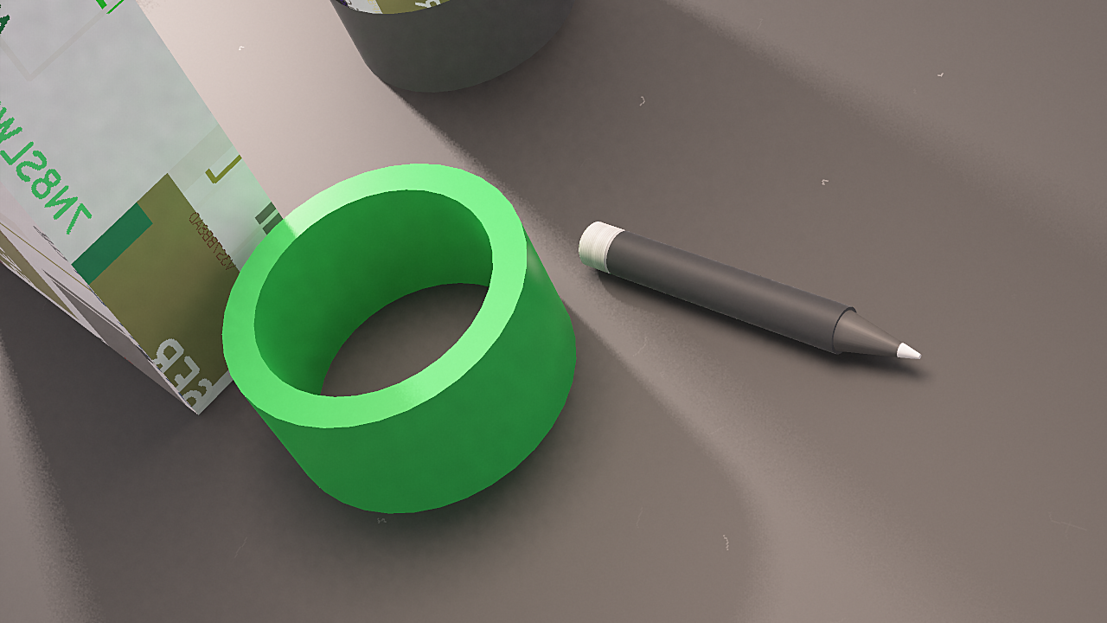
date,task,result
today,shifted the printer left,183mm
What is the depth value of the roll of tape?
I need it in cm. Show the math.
Real size ≈ 9.3 cm
Opposite edges: (261, 415), (543, 265)
Apparent size = √((543 − 261)² + (415 − 265)²) = 319 px
Focal length ≈ 1760 px
Depth = focal length × real size / apparent size = 1760 × 9.3 / 319 = 51.3 cm
